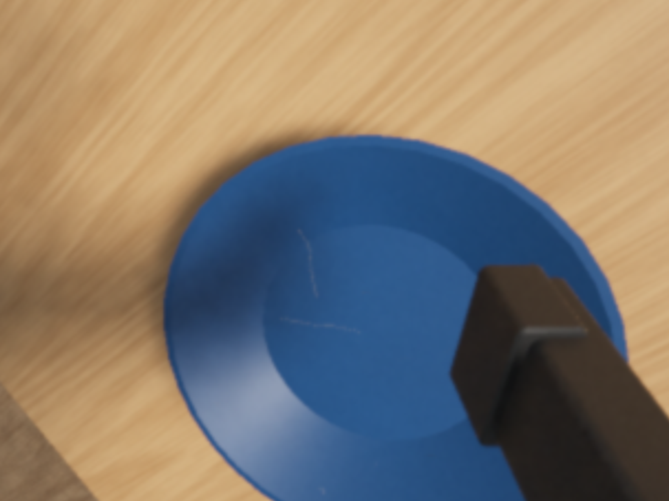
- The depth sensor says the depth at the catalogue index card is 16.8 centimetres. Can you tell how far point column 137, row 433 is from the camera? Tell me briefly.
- Point column 137, row 433 is at a depth of 27.2 centimetres.
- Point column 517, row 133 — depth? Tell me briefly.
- The depth at point column 517, row 133 is 19.9 centimetres.
